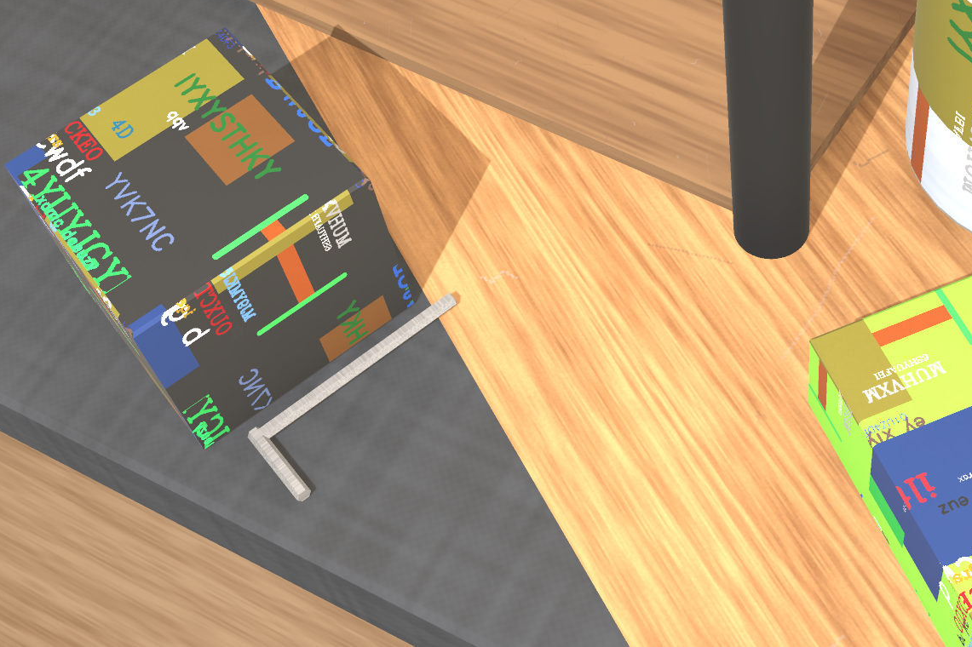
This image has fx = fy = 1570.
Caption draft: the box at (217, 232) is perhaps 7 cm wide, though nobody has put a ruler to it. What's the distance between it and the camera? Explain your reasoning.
True size: about 6.4 cm
Endpoints: (101, 309), (337, 144)
Size in pixels = sqrt((337 - 101)^2 + (309 - 144)^2) = 288 px
Depth = focal length * true size / size in pixels = 1570 * 6.4 / 288 = 34.9 cm
